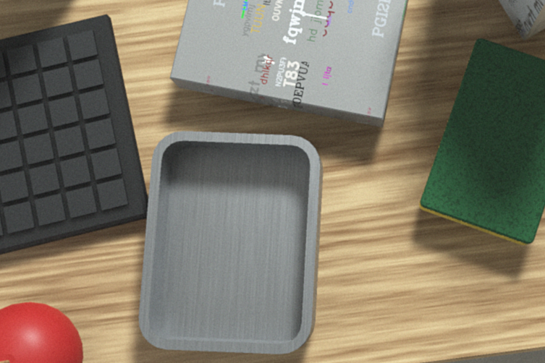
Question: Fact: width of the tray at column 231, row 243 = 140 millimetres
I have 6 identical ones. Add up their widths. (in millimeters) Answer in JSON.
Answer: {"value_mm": 840}

